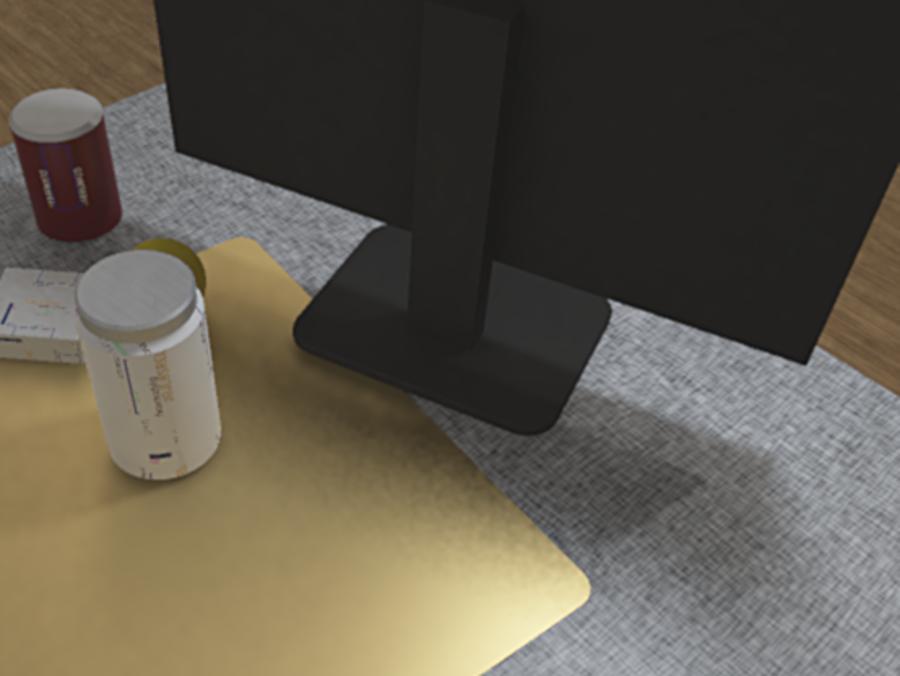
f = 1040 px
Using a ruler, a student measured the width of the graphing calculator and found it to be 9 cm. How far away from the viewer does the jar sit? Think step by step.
Actual span ≈ 7.7 cm
Opposite edges: (89, 379), (209, 349)
Span in pixels = √((209 - 89)² + (379 - 349)²) = 124 px
Depth = focal length · actual span / span in pixels = 1040 · 7.7 / 124 = 64.6 cm
